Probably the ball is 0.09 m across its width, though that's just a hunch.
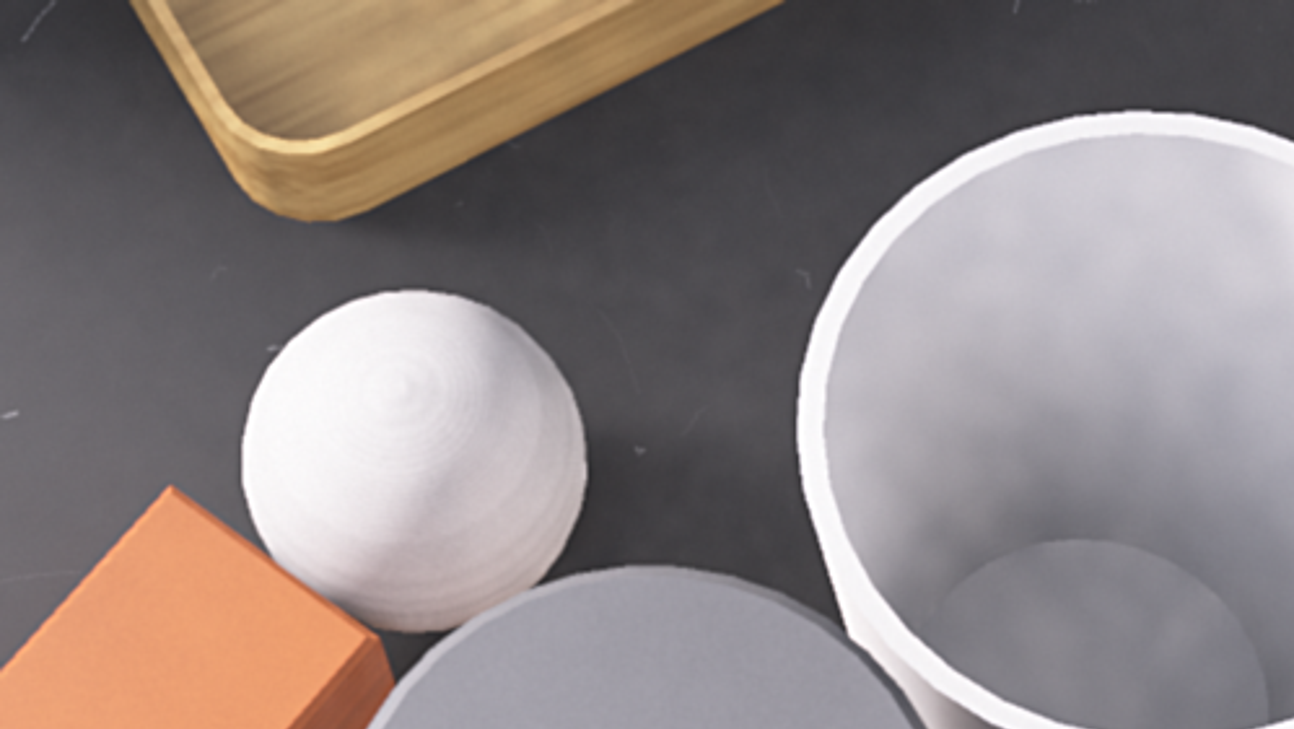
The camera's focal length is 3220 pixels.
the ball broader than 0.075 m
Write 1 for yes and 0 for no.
0

